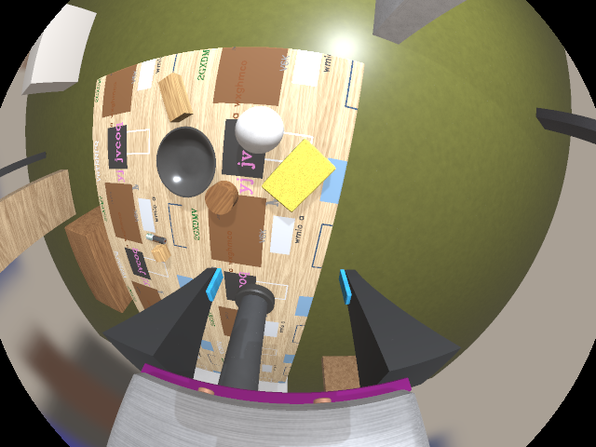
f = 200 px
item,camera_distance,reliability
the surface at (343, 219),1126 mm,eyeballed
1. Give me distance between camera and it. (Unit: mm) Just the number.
1311
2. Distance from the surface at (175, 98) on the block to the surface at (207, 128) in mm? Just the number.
76
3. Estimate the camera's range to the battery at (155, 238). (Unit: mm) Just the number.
344
